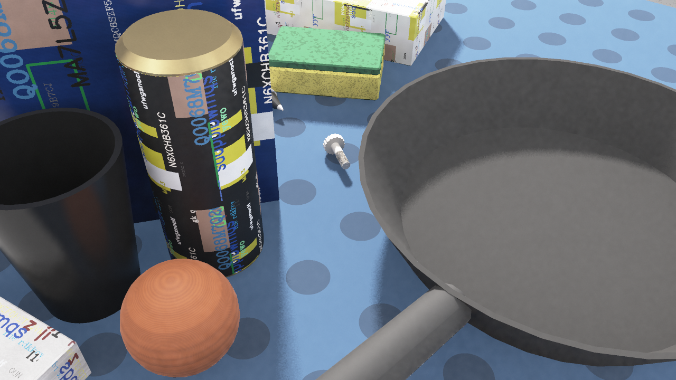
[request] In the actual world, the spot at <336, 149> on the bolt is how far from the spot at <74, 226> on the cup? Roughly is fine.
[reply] roughly 19 cm
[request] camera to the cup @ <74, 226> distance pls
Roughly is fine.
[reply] roughly 25 cm
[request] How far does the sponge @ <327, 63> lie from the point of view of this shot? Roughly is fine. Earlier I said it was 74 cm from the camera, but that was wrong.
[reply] roughly 44 cm
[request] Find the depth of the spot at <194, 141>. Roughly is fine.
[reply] roughly 25 cm
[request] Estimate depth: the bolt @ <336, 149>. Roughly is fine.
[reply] roughly 39 cm
